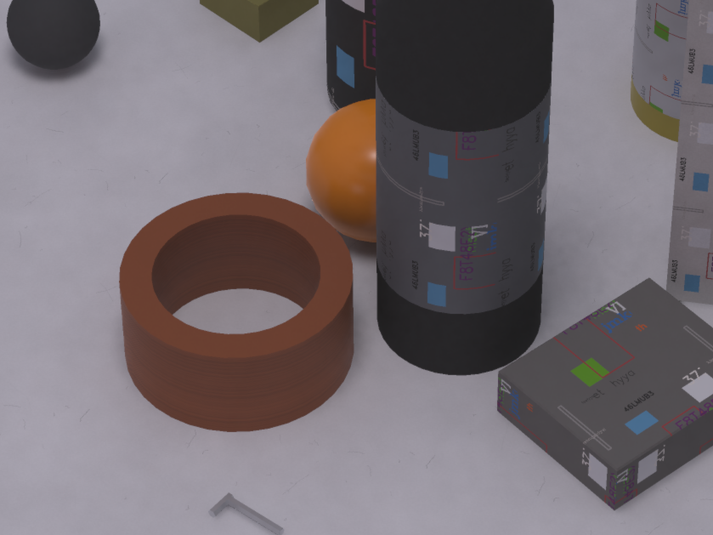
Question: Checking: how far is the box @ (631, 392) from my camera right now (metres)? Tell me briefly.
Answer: Somewhere near 1.51 metres.

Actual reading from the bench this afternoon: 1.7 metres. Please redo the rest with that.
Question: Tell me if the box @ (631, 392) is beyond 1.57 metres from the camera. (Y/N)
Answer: Y

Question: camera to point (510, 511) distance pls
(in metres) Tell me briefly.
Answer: That's 1.69 metres.

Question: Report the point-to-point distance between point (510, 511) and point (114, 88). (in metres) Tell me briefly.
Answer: Straight line: 0.38 metres.

